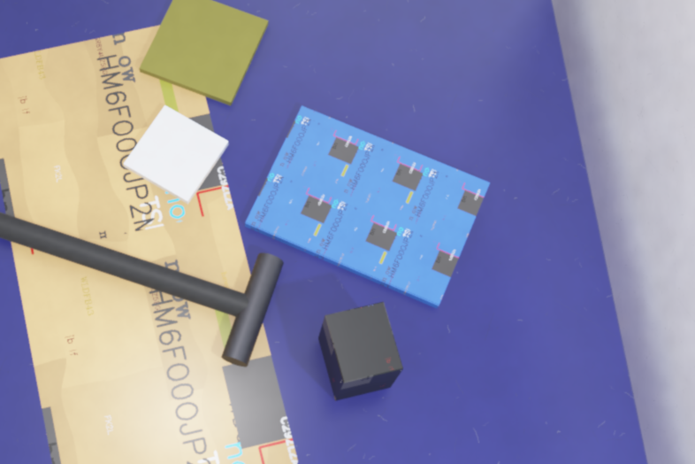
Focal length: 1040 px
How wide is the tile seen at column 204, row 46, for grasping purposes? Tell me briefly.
My estimate is 105 mm.
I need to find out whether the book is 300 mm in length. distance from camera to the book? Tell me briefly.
Approximately 1046 mm.
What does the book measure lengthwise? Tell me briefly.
About 208 mm.
